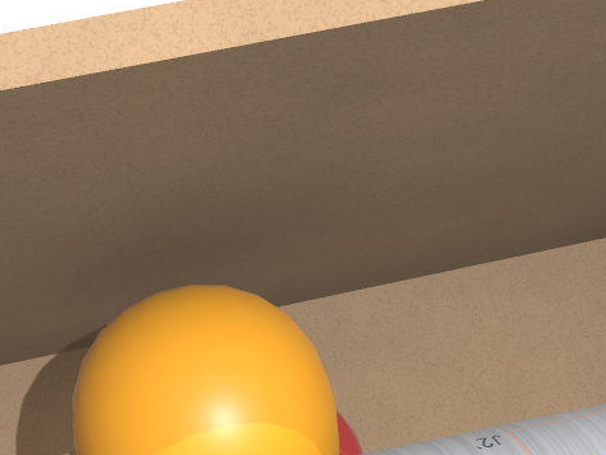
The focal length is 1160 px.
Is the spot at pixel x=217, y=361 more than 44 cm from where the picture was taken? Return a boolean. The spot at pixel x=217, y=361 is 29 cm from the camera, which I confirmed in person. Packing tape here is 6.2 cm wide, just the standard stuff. false
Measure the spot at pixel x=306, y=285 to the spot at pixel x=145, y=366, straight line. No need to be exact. about 13 cm
